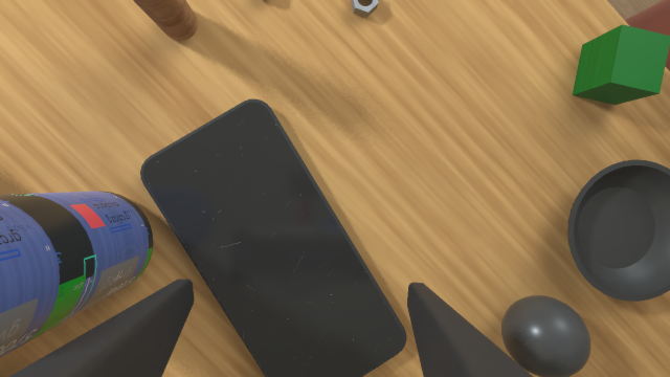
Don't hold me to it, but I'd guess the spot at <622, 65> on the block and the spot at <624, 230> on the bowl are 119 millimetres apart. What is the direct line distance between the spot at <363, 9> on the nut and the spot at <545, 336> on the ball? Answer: 185 millimetres
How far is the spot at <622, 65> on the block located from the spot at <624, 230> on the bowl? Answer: 91 millimetres
